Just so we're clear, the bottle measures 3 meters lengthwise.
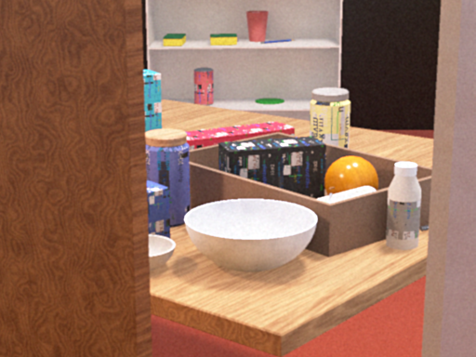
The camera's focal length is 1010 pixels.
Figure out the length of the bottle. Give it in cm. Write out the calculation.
3 meters can't be right, so I'll go by the picture.
Depth ~ 140.5 cm
Opposite edges: (402, 249), (406, 162)
Size in the image = sqrt((406 - 402)**2 + (249 - 162)**2) = 87 px
Physical size = depth * size in the image / focal length = 140.5 * 87 / 1010 = 12.1 cm
